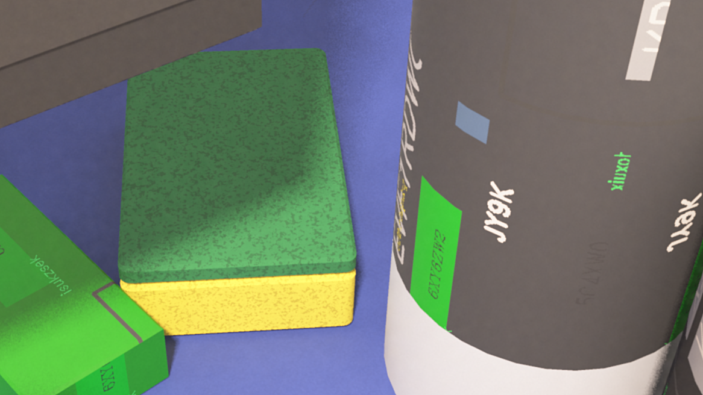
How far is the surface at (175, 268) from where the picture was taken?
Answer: 30.2 cm
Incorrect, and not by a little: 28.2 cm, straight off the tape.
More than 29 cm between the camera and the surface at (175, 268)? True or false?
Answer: false
